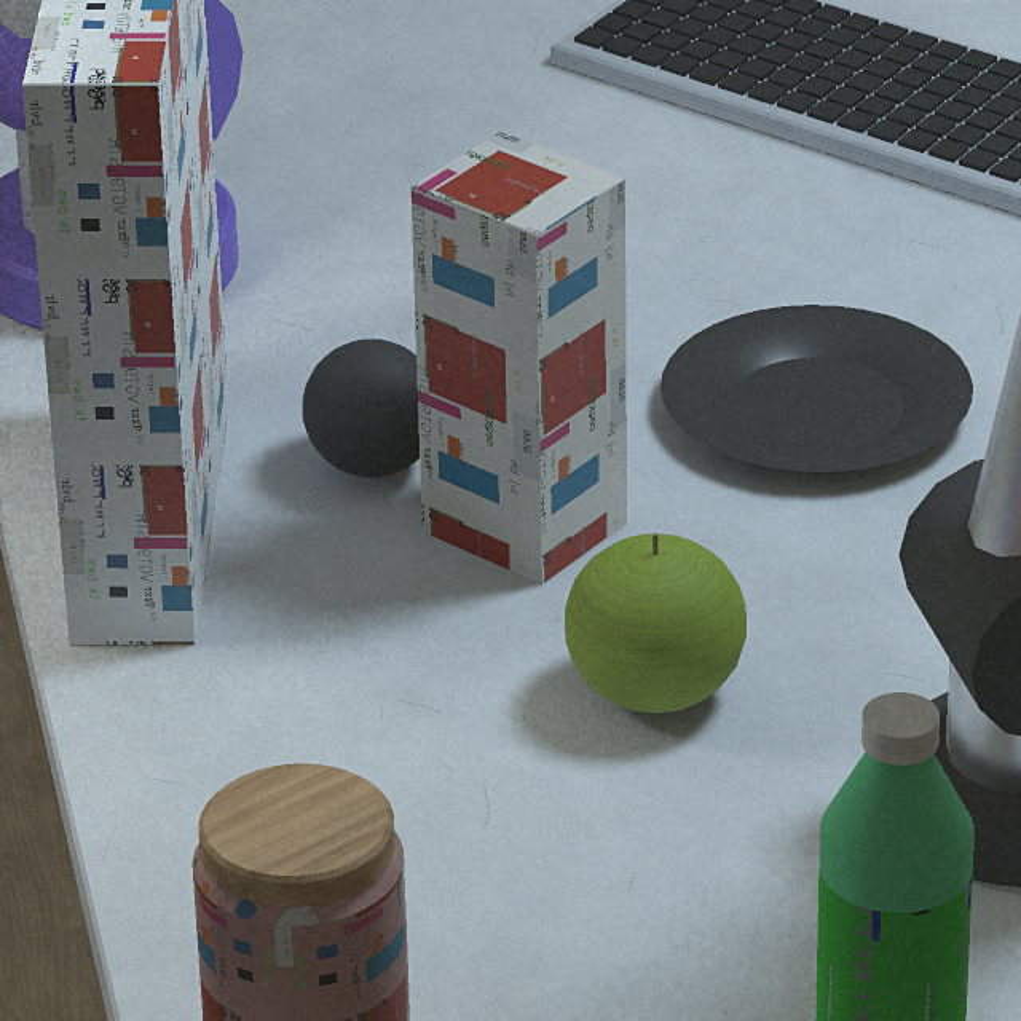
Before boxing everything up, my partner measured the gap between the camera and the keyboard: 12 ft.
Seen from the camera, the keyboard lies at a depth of 12 ft.
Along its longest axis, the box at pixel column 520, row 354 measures 0.9 ft.
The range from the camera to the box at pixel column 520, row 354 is 10.1 ft.
